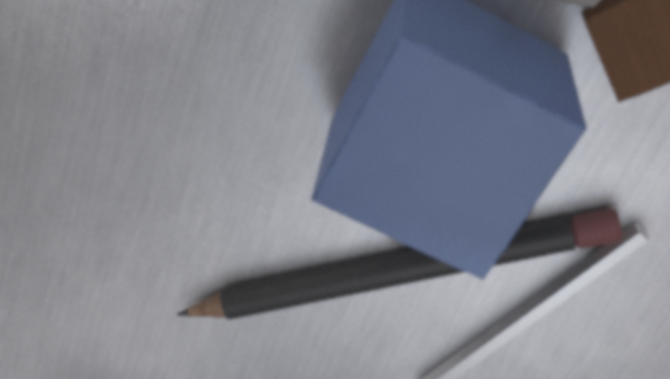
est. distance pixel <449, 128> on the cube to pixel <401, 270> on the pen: 6 centimetres
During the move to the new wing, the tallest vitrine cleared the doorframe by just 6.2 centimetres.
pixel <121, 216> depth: 26 centimetres
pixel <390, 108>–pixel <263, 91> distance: 5 centimetres
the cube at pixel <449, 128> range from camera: 19 centimetres
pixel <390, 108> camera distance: 19 centimetres
